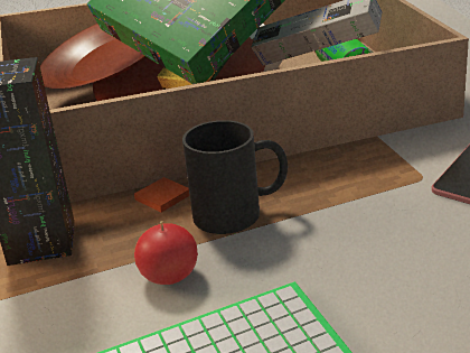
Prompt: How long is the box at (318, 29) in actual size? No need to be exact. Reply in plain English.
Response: Maybe 0.19 meters.

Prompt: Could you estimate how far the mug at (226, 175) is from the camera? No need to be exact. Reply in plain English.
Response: It's 0.81 meters away.

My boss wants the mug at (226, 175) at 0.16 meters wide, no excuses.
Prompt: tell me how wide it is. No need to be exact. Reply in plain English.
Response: Just about 0.11 meters.

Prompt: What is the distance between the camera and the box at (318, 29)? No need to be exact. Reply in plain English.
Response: 1.02 meters or so.

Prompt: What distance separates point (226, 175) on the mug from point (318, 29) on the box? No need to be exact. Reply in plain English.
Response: approx 0.3 meters

